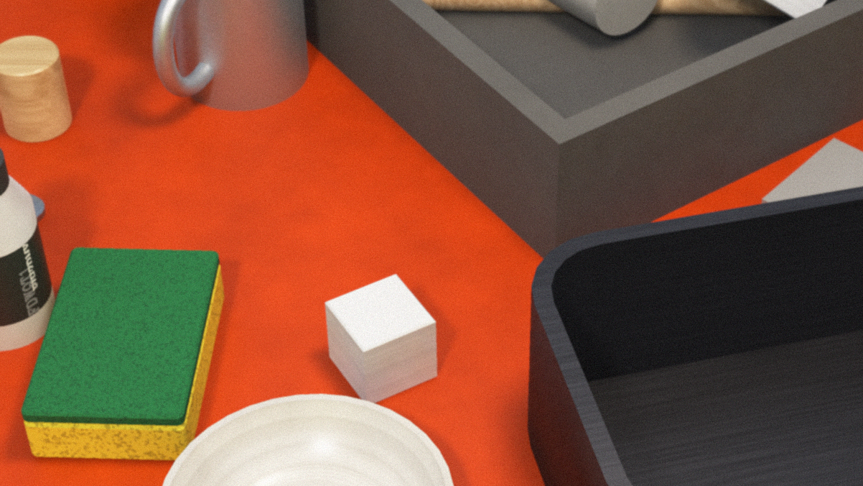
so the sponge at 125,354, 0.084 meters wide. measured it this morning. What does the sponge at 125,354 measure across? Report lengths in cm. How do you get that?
Real size: about 8.4 cm (from the question)
No estimate is needed, so the answer is 8.4 cm.
